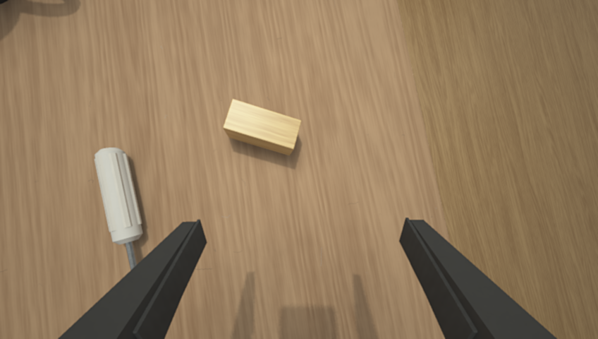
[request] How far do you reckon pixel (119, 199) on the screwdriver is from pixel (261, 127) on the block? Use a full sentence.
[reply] The Euclidean distance from pixel (119, 199) on the screwdriver to pixel (261, 127) on the block measures 108 mm.
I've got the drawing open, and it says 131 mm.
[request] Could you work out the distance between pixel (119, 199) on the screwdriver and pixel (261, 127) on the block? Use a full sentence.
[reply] As the crow flies, pixel (119, 199) on the screwdriver to pixel (261, 127) on the block is 131 mm.
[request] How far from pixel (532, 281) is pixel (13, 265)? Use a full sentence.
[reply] Pixel (13, 265) and pixel (532, 281) are 1966 mm apart.
